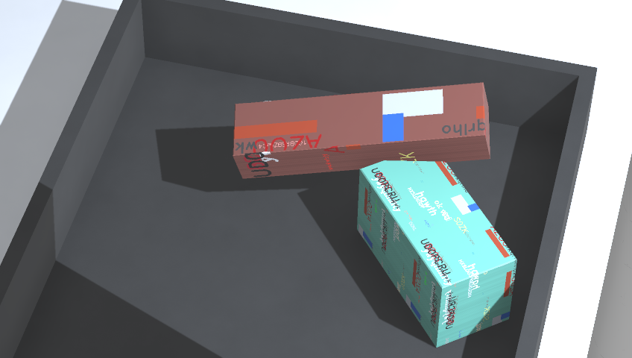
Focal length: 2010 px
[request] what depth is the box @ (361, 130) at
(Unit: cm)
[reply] 156 cm
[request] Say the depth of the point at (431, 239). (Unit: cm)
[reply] 152 cm
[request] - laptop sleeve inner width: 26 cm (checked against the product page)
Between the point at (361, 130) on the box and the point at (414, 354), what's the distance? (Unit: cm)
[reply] 18 cm
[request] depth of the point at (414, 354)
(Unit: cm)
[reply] 154 cm
